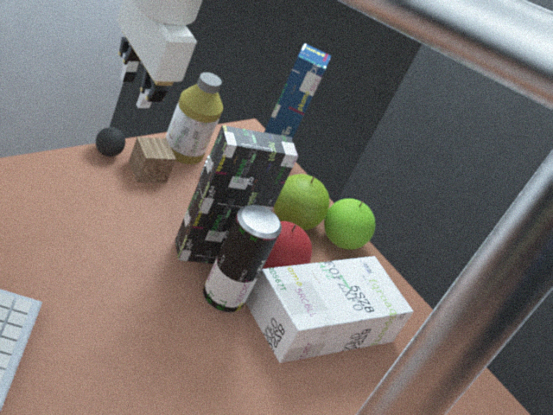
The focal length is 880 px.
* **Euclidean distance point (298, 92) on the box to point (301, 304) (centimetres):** 34.6
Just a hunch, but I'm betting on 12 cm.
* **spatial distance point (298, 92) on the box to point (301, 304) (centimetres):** 34.6
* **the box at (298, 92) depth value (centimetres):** 123.1
